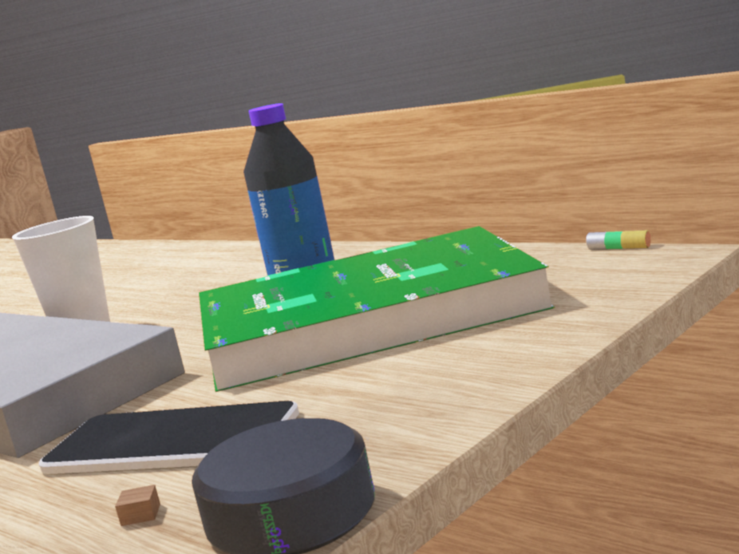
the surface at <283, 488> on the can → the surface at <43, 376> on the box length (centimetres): 29.2
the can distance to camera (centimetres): 44.3
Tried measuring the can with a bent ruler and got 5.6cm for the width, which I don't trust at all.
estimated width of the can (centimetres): 8.2
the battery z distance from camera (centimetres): 81.3
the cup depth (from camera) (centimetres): 84.4
